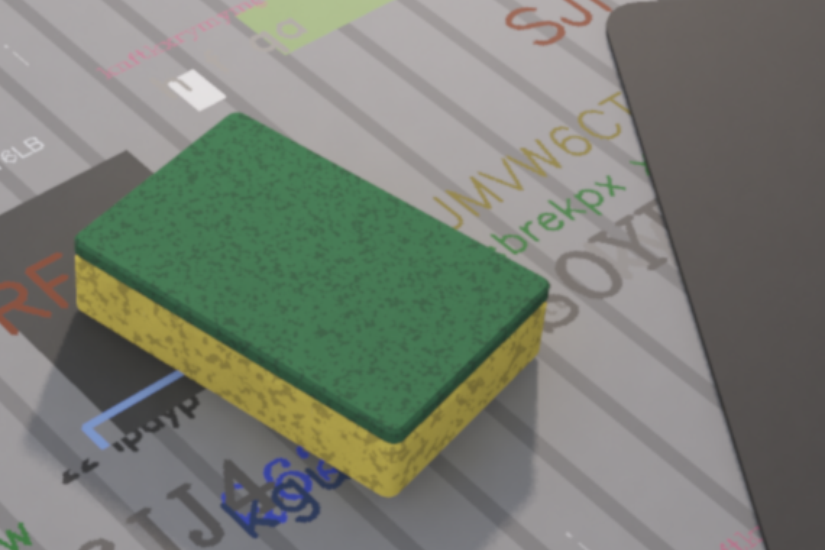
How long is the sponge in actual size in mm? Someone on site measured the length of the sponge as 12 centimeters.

120

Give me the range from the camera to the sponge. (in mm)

639

